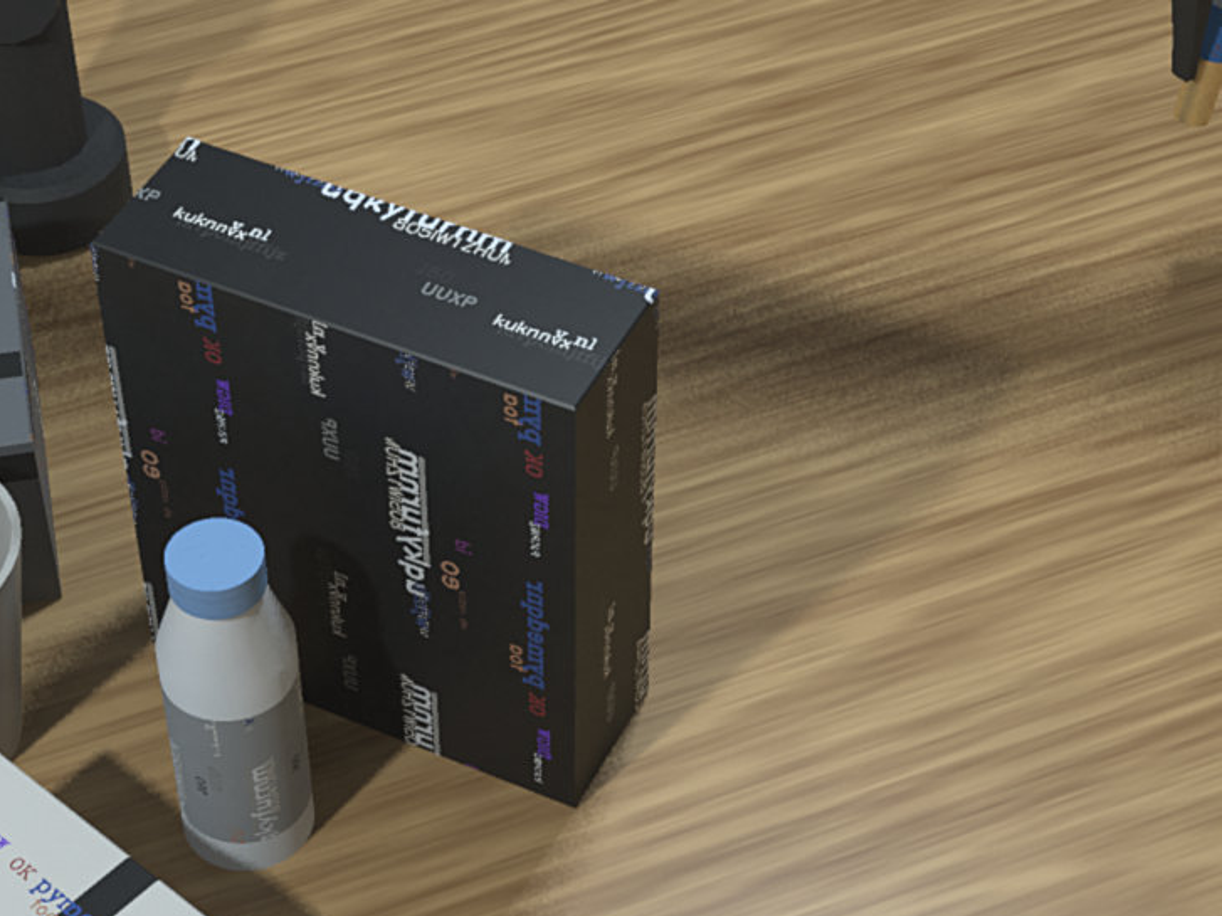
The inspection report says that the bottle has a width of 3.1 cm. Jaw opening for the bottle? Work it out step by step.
Physical size = 3.1 cm (from the question)
So the width is 3.1 cm.
